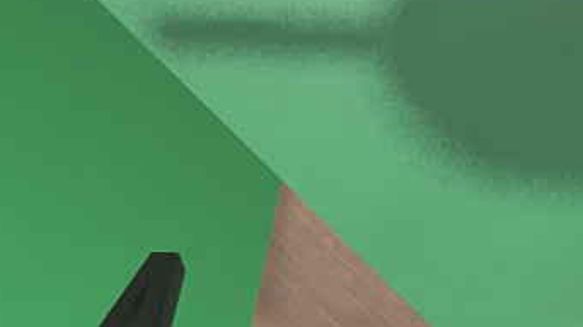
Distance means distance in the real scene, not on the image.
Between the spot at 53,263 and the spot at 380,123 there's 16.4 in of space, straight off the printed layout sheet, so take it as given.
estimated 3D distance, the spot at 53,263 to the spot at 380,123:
16.4 in
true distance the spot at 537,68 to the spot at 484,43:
0.7 in
